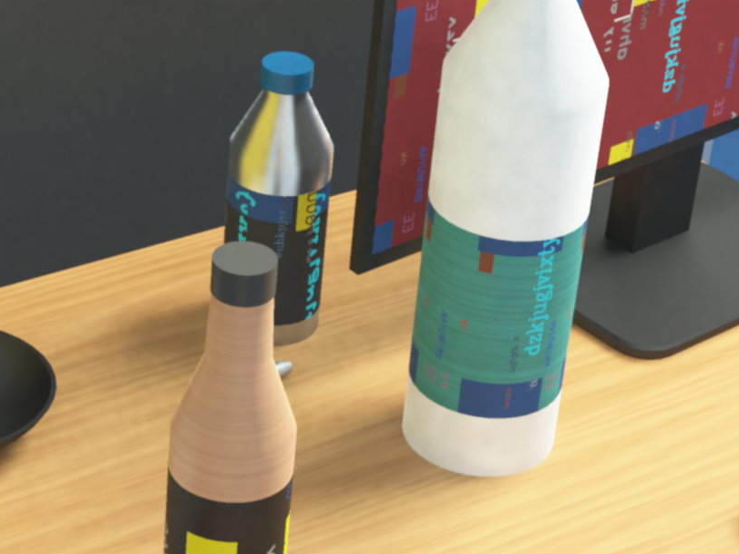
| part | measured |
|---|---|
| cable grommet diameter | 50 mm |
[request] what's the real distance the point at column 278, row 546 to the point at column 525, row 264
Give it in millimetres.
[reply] 226 mm.
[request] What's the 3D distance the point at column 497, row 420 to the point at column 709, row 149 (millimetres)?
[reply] 1699 mm.
